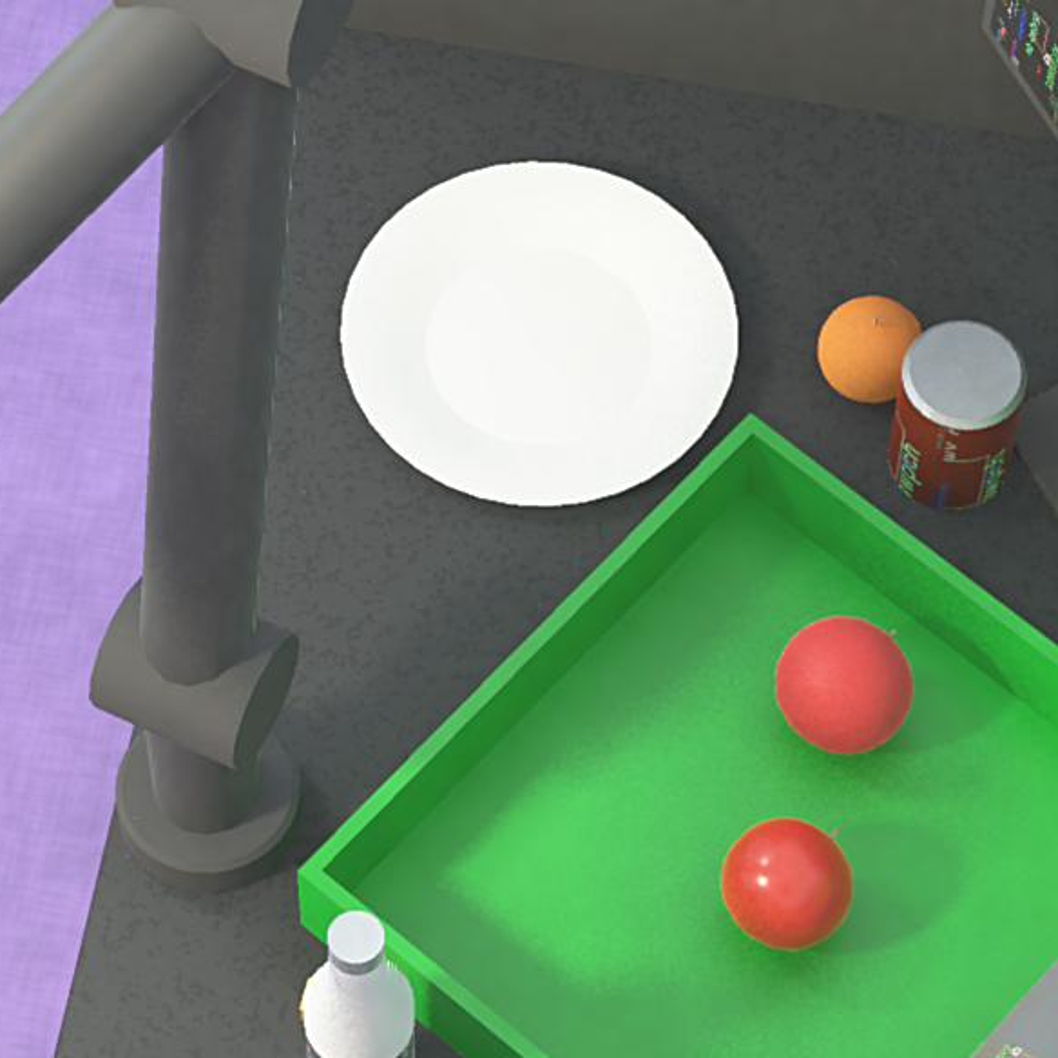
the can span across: 0.2 ft
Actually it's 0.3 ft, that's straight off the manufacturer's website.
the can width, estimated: 0.3 ft
